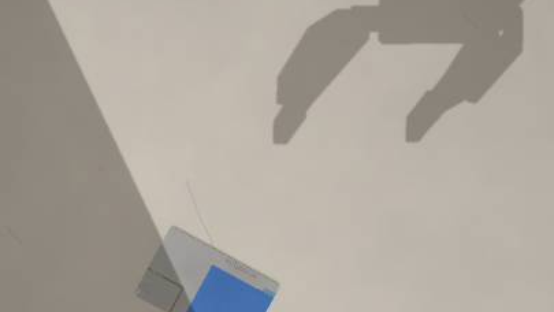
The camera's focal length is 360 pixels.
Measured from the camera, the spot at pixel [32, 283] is 21 centimeters away.
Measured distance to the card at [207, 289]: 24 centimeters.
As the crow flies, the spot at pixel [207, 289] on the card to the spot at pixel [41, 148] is 15 centimeters.
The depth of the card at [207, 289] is 24 centimeters.
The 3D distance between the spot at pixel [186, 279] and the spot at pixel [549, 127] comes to 28 centimeters.
